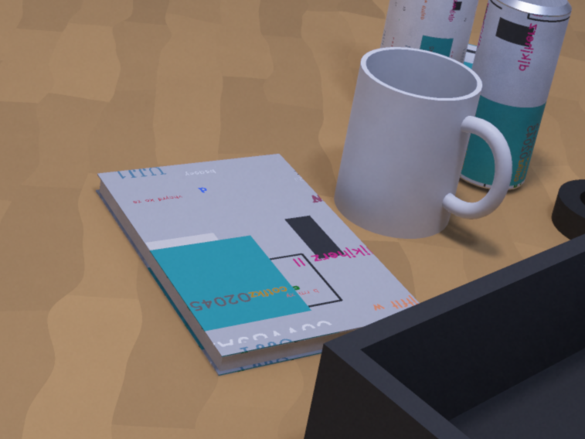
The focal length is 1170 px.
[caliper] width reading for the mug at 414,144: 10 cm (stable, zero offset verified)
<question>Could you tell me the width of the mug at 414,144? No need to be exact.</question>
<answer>10 cm wide.</answer>
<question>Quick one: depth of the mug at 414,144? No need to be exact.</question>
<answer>It's 67 cm away.</answer>
